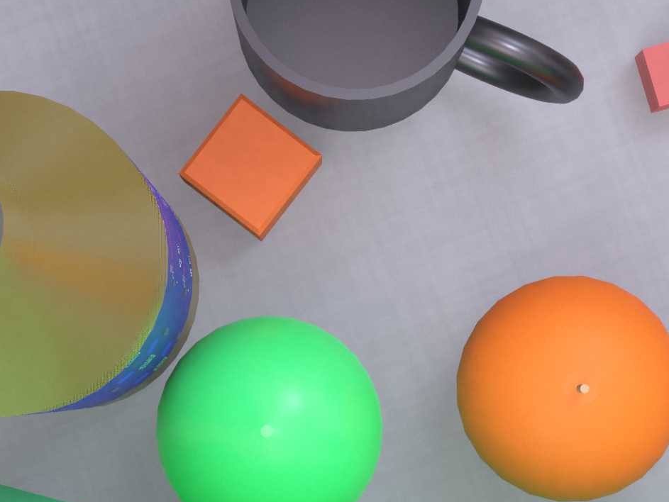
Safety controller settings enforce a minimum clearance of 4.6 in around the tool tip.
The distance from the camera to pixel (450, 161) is 29.2 in.
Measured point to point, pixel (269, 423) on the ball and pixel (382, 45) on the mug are 5.4 in apart.
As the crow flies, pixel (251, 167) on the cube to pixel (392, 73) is 2.3 in.
